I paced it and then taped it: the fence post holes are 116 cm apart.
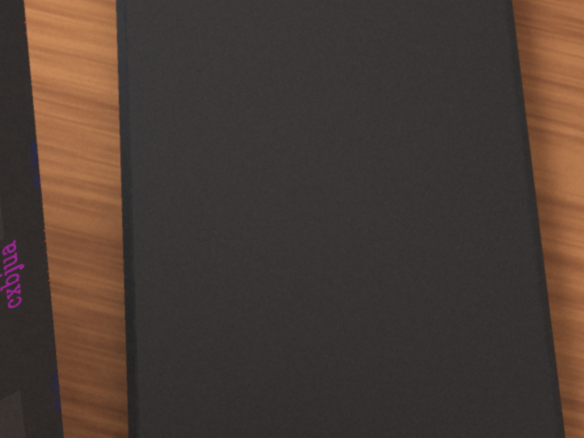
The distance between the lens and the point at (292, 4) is 68 cm.
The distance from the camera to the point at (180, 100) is 66 cm.
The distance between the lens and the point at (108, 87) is 68 cm.
